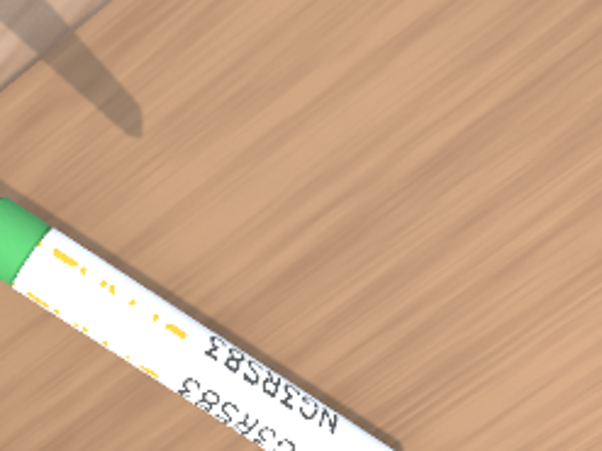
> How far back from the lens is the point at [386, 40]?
18.4 centimetres
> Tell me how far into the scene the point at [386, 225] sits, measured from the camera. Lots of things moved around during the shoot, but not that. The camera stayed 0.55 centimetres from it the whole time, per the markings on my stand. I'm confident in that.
It looks closer to 19.3 centimetres, so I'd double-check that 0.55 centimetres.
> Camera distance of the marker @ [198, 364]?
18.3 centimetres
